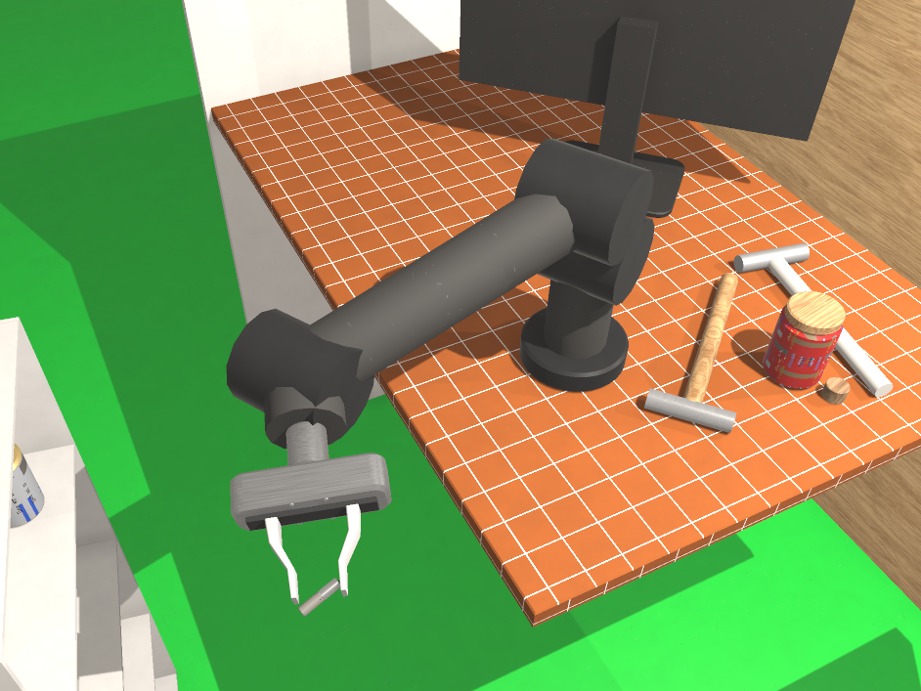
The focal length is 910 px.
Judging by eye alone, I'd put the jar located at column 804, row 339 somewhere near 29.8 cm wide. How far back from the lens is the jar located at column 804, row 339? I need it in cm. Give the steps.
Actual size ~ 7.4 cm
Edges: (775, 328), (832, 351)
Size in pixels = sqrt((832 - 775)**2 + (351 - 328)**2) = 61 px
Distance from the camera = focal length * actual size / size in pixels = 910 * 7.4 / 61 = 110.4 cm
